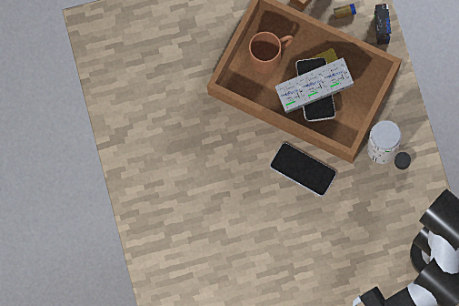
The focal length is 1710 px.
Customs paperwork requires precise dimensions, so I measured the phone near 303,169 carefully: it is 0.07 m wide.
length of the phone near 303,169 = 0.15 m
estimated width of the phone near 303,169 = 0.07 m
